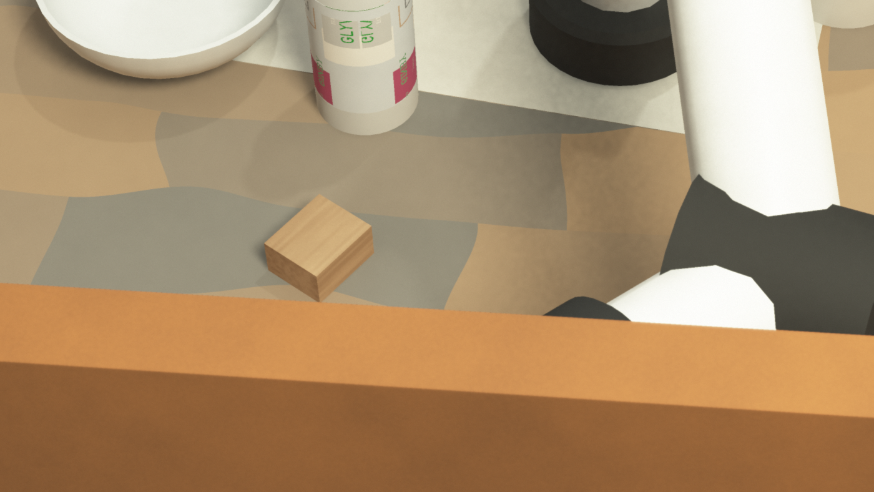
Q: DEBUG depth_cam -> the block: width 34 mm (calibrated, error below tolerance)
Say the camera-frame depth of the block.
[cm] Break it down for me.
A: Real span = 3.4 cm (your figure)
Edges: (284, 280), (353, 215)
Span in the image = sqrt((353 - 284)^2 + (280 - 215)^2) = 95 px
Focal length ≈ 2180 px
Depth = focal length * real span / span in the image = 2180 * 3.4 / 95 = 78.0 cm
